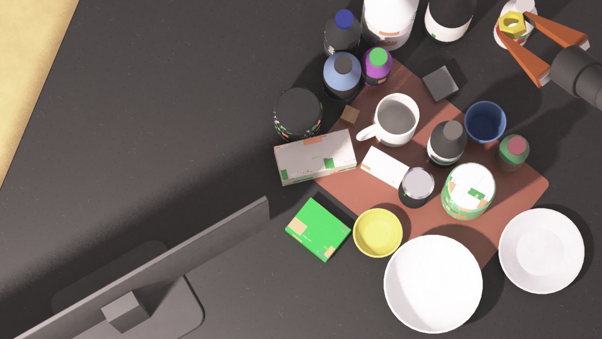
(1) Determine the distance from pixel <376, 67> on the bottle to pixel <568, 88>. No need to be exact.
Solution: About 43 cm.
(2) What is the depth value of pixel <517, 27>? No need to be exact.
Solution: About 336 cm.
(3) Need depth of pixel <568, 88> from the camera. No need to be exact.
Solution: About 326 cm.
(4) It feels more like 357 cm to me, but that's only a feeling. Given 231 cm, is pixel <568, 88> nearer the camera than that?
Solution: No.
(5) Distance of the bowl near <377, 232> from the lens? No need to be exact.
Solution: About 367 cm.
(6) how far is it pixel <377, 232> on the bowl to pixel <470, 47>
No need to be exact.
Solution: About 36 cm.
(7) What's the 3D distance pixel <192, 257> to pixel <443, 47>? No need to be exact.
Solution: About 62 cm.
